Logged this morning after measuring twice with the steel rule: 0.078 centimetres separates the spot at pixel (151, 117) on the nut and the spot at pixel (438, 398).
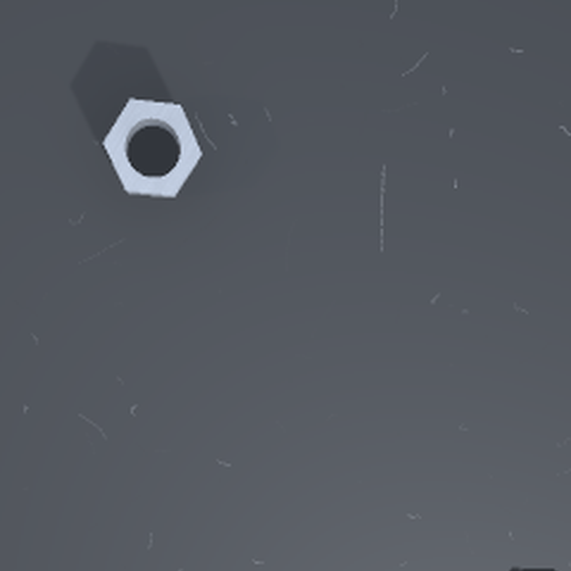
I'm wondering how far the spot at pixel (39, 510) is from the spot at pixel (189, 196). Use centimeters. about 15.4 centimetres
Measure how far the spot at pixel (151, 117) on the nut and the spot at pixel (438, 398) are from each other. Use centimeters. Roughly 17.4 centimetres. The 0.078 centimetres figure must have the wrong number or unit.
